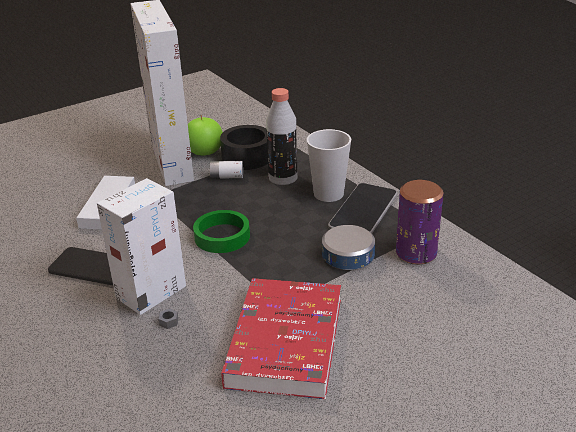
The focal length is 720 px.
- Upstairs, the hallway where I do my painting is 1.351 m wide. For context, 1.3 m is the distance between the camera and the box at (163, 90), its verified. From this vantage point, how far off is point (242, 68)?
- 3.707 m.
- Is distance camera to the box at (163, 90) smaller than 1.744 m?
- Yes.
